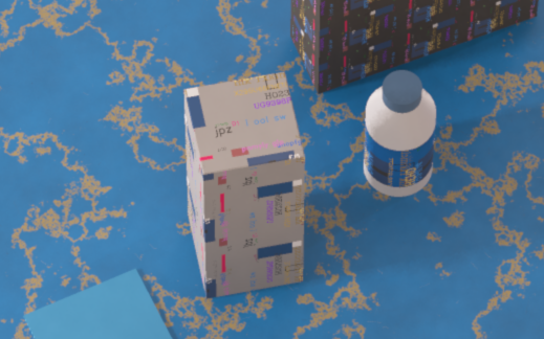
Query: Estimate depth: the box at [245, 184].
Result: ~3.13 m
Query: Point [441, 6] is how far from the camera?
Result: ~3.32 m
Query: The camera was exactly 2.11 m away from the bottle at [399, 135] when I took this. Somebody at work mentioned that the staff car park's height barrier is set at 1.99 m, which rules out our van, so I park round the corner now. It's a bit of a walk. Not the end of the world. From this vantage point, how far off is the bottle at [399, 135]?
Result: 2.11 m
